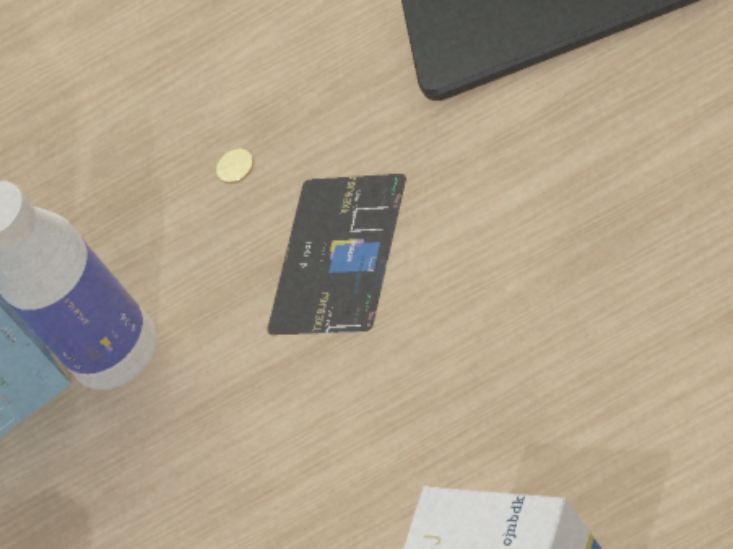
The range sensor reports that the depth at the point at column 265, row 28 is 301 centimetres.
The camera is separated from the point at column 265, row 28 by 301 centimetres.
